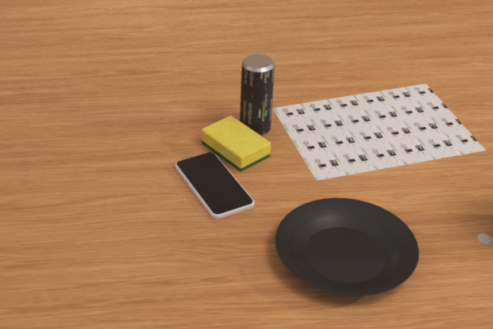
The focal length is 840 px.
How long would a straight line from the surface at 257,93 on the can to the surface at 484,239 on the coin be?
0.41 m.
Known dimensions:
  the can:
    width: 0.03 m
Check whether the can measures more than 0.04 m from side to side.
No.
